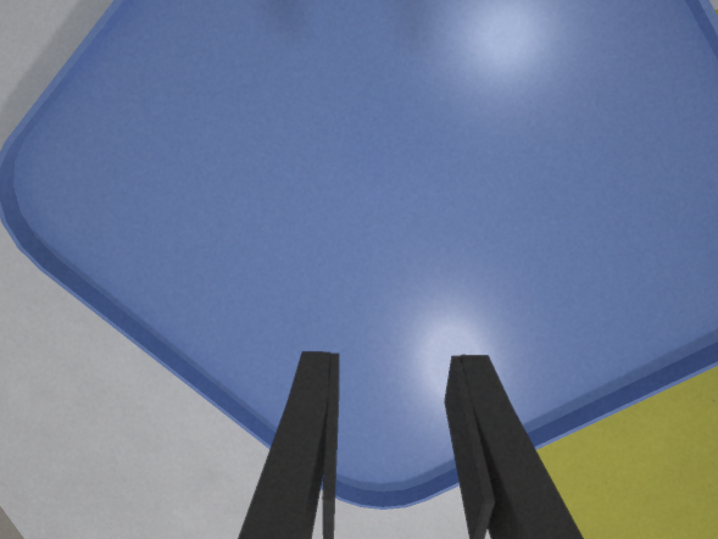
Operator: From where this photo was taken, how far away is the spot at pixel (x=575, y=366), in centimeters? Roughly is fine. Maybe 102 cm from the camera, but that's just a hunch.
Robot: 25 cm.
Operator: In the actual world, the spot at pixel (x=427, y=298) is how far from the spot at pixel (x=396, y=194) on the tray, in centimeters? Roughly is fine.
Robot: 5 cm.
